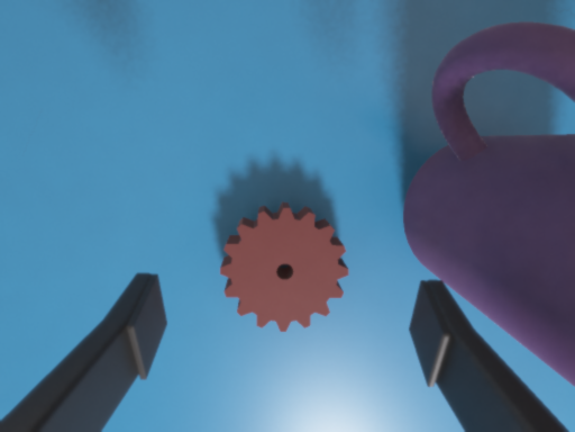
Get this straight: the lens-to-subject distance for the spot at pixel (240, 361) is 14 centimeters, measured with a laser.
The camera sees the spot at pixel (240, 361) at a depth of 14 centimeters.
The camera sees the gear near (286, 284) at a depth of 12.3 centimeters.
